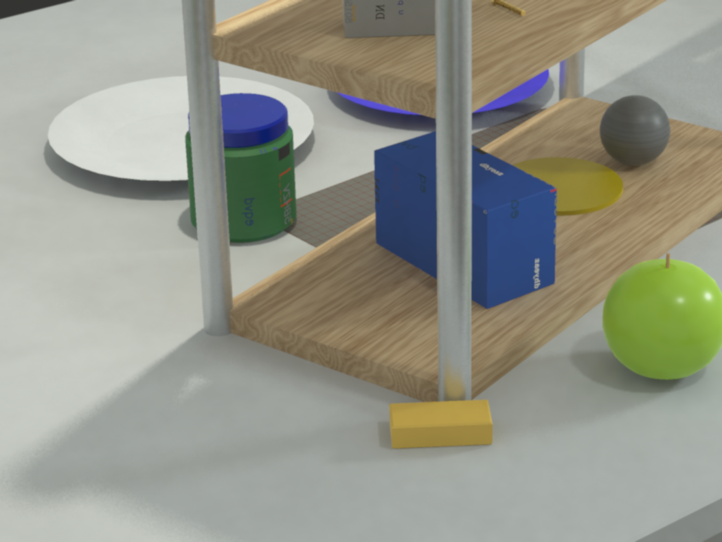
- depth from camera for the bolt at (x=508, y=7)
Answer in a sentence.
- The z-distance from the camera to the bolt at (x=508, y=7) is 1.37 metres.
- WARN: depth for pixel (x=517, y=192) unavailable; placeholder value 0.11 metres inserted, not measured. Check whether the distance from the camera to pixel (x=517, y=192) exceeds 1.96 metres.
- Nope.
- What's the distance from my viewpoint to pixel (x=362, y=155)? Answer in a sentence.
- The camera is separated from pixel (x=362, y=155) by 1.72 metres.
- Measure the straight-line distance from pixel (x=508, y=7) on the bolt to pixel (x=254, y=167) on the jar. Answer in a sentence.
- The direct distance between pixel (x=508, y=7) on the bolt and pixel (x=254, y=167) on the jar works out to 0.27 metres.
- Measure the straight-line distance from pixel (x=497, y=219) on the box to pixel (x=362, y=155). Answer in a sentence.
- As the crow flies, pixel (x=497, y=219) on the box to pixel (x=362, y=155) is 0.33 metres.
